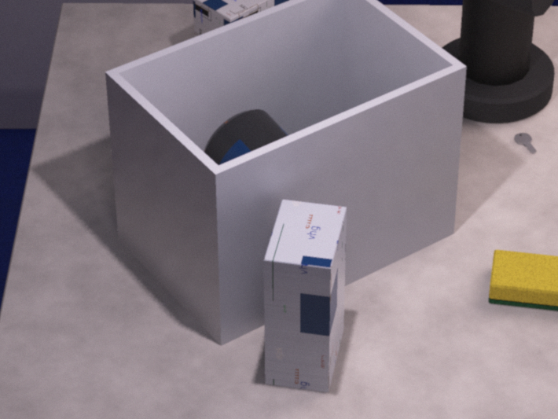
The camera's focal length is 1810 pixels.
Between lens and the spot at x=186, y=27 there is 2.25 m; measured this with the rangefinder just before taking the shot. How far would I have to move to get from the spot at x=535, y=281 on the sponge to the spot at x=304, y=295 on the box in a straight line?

0.29 m.

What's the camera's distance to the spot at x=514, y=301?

1.85 m.

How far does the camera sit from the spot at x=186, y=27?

2.25 m.

